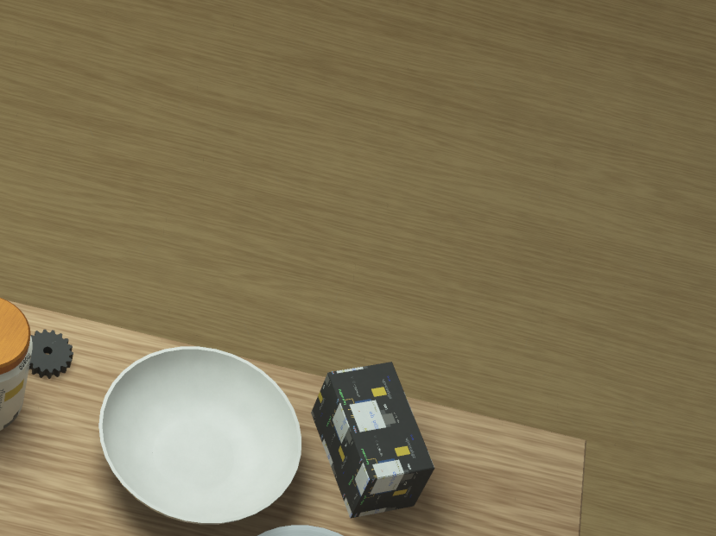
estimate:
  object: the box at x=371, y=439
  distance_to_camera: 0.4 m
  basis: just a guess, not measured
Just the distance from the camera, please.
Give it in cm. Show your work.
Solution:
Actual size: about 9.0 cm
Opposite edges: (326, 455), (415, 422)
Size in the image = sqrt((415 - 326)^2 + (455 - 422)^2) = 95 px
Focal length: about 1910 px
Distance from the camera = focal length * actual size / size in the image = 1910 * 9.0 / 95 = 180.9 cm
